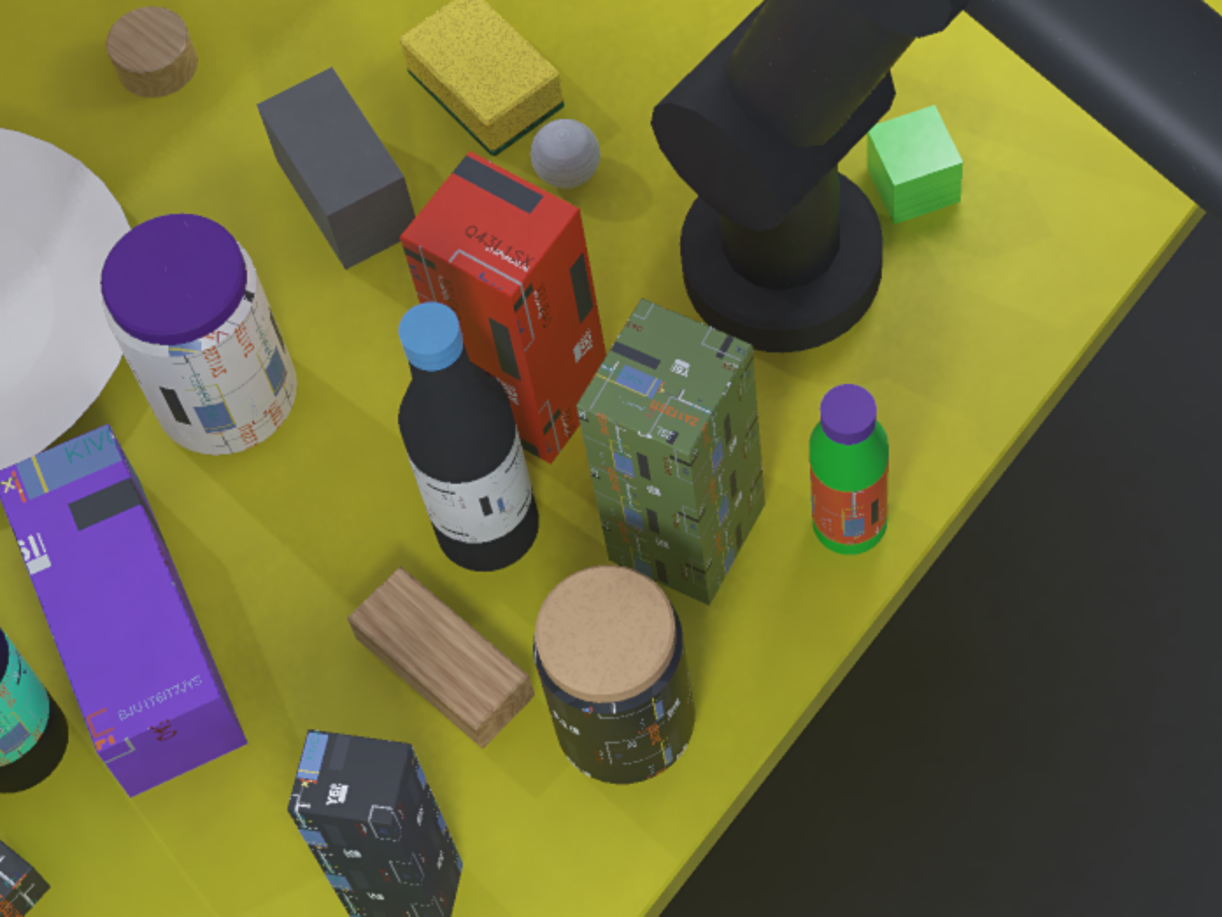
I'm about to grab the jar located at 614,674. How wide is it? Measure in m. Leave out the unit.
0.07

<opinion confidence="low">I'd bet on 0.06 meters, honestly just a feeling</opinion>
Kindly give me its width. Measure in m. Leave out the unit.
0.07

